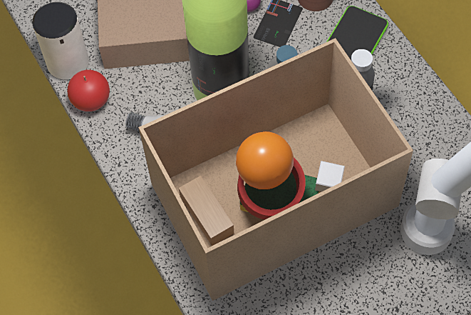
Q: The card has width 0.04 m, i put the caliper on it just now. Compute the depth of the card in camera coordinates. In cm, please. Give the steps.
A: Real span: about 4.0 cm, as given
Edges: (263, 16), (292, 29)
Span in the image = sqrt((292 - 263)^2 + (29 - 16)^2) = 32 px
Focal length: about 990 px
Depth = focal length * real span / span in the image = 990 * 4.0 / 32 = 123.8 cm
